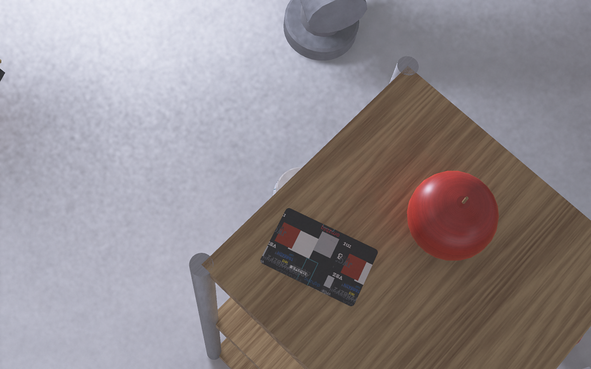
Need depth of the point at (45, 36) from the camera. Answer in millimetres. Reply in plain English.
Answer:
1268 millimeters.
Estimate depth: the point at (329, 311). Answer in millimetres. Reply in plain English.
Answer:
About 663 millimeters from the camera.
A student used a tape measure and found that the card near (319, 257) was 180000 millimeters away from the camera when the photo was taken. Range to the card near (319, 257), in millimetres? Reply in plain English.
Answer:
That 180000 millimeters doesn't fit this picture. I'd estimate 678 millimeters.
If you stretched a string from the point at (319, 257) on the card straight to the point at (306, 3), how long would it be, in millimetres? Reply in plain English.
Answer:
About 589 millimeters, straight-line.
